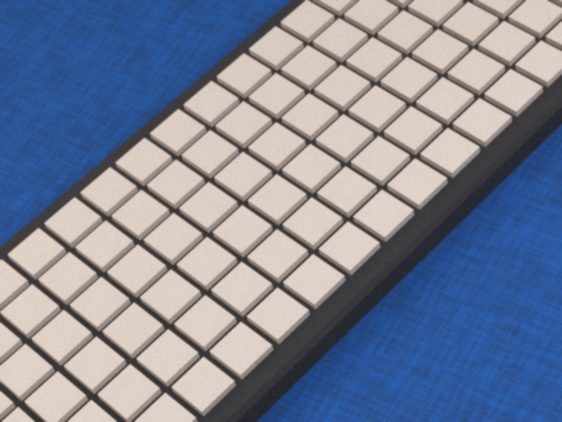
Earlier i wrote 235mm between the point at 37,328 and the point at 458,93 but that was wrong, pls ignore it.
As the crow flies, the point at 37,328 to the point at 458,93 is 187mm.
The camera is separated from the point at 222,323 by 556mm.
